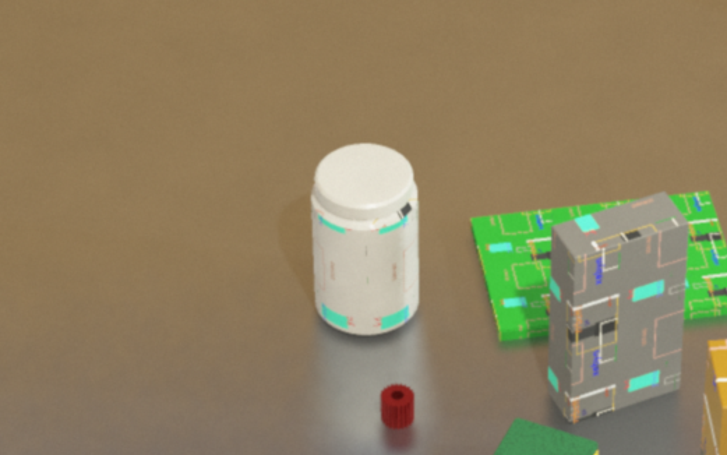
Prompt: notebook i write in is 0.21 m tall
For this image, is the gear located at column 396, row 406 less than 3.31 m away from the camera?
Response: yes

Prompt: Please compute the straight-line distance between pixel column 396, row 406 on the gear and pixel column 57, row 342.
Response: roughly 0.27 m

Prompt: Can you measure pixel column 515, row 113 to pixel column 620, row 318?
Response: Straight line: 0.35 m.

